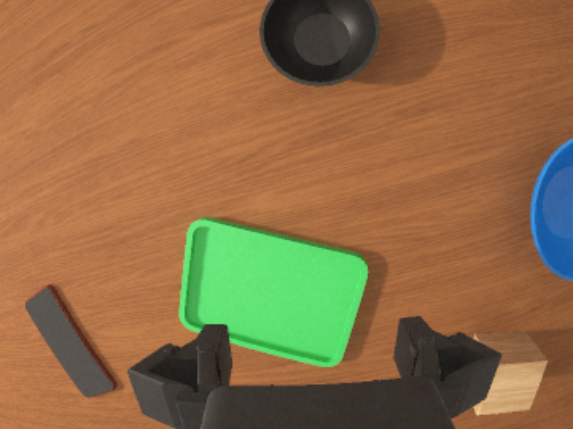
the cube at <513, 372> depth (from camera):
23.5 cm
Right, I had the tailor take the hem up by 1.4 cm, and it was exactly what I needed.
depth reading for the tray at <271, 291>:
30.7 cm
